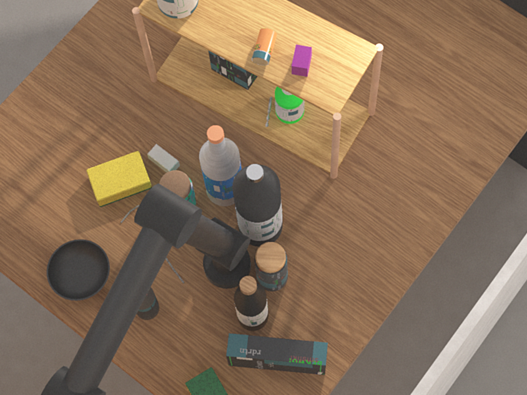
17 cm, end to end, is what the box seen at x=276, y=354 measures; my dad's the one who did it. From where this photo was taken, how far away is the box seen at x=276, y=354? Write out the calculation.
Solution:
True size = 17.0 cm (given)
Edges: (226, 349), (326, 358)
Apparent size = √((326 − 226)² + (358 − 349)²) = 100 px
Focal length ≈ 1270 px
Distance = focal length × true size / apparent size = 1270 × 17.0 / 100 = 215.9 cm
